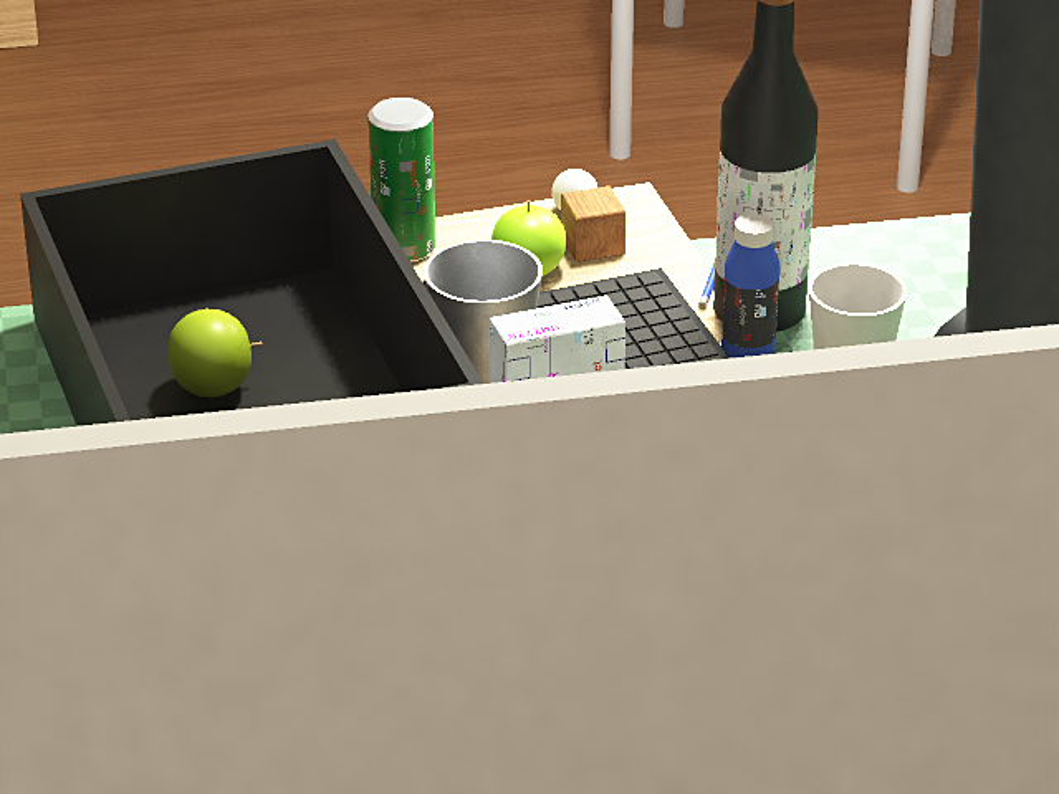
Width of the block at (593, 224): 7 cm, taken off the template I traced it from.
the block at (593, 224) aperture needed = 7 cm
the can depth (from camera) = 338 cm
